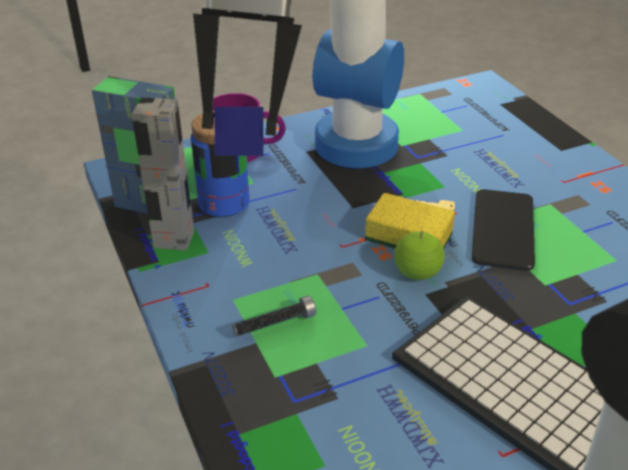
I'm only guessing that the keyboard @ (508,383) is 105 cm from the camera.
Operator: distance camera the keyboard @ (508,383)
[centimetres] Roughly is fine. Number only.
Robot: 80
